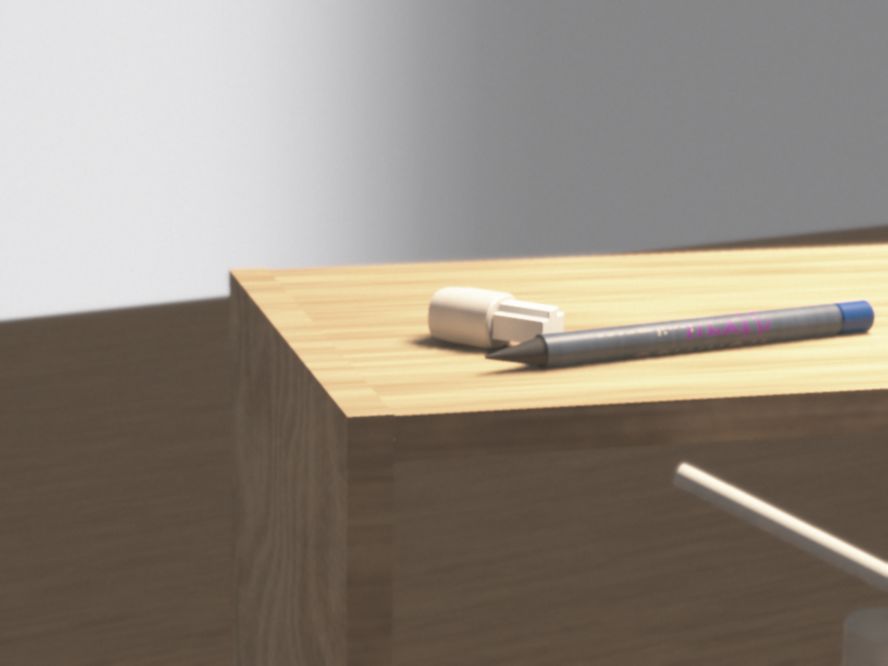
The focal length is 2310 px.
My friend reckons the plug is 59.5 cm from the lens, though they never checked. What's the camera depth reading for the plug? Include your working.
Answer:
Actual size ~ 3.6 cm
Opposite edges: (429, 310), (562, 330)
Size in pixels = sqrt((562 - 429)**2 + (330 - 310)**2) = 134 px
Distance from the camera = focal length * actual size / size in pixels = 2310 * 3.6 / 134 = 62.1 cm
